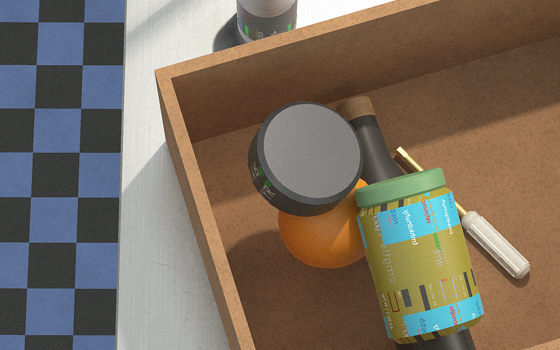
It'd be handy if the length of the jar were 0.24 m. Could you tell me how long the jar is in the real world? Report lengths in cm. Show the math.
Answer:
Depth ≈ 150.9 cm
Edge pixels: (397, 177), (439, 336)
Apparent size = sqrt((439 - 397)^2 + (336 - 177)^2) = 164 px
Focal length ≈ 2010 px
Actual size = depth * apparent size / focal length = 150.9 * 164 / 2010 = 12.3 cm
